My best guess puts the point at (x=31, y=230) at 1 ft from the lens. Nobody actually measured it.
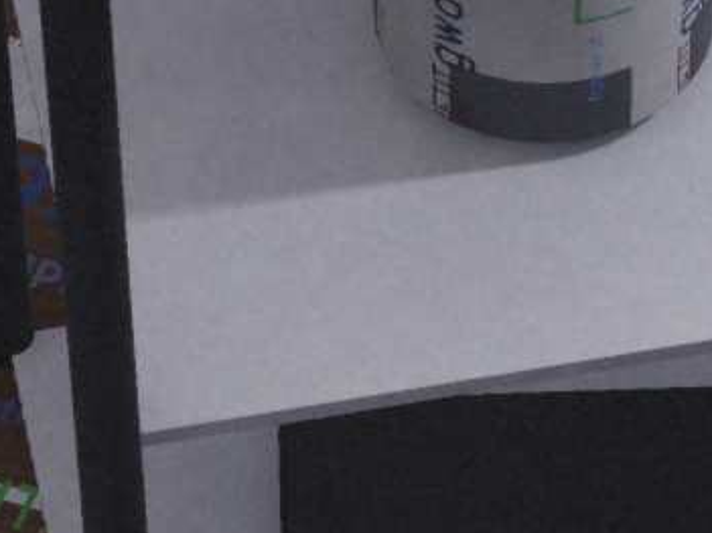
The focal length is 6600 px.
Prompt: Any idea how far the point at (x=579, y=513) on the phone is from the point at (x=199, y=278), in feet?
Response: around 1 ft

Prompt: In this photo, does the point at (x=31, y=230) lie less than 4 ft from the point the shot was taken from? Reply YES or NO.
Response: NO

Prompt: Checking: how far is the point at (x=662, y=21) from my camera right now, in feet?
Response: around 5 ft

